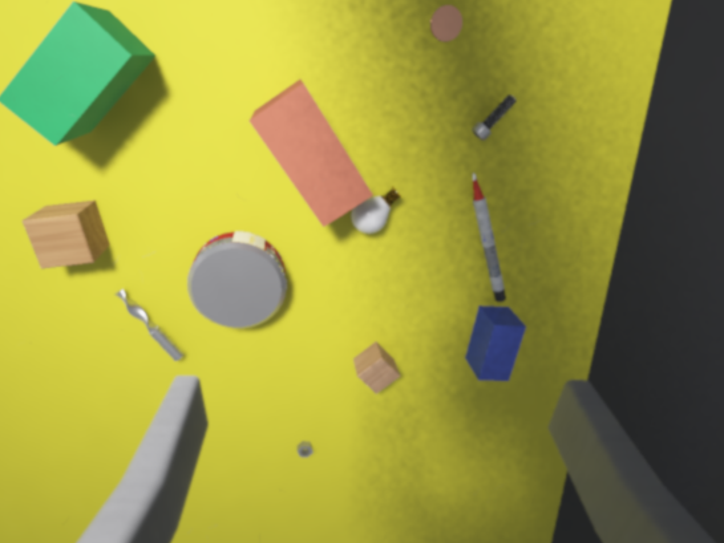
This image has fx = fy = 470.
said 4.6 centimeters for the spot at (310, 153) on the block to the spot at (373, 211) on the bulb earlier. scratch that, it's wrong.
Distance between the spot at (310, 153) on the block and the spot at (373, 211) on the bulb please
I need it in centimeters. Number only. 8.8
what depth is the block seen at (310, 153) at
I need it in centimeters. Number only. 33
